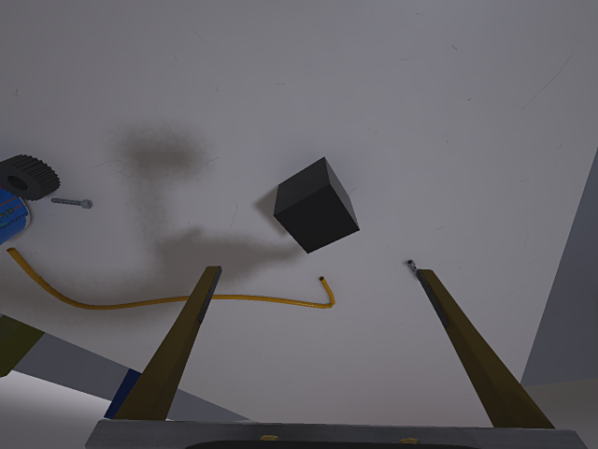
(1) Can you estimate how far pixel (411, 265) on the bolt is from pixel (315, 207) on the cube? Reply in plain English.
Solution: roughly 14.5 centimeters
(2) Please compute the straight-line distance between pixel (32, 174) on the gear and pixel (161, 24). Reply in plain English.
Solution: It's about 14.5 centimeters.
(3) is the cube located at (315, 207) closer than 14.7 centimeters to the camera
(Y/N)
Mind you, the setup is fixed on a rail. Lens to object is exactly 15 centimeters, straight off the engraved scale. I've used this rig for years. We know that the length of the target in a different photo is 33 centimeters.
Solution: N
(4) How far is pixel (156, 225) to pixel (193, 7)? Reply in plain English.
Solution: It comes to 17.2 centimeters.
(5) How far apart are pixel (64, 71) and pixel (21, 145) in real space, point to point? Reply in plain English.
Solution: I get 7.8 centimeters.
